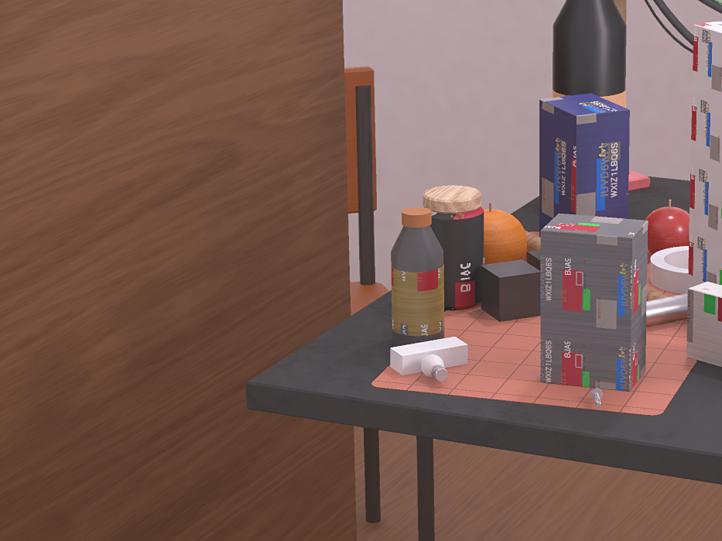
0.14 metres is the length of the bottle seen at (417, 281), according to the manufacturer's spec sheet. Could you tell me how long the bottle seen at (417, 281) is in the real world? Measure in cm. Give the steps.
Physical size ≈ 14.0 cm (from the question)
There's nothing to calculate: the length is 14.0 cm.
